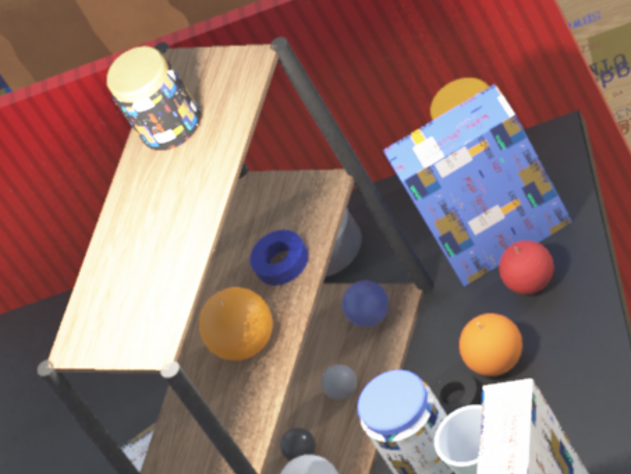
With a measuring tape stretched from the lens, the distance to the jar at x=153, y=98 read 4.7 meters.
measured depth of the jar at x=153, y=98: 4.7 meters
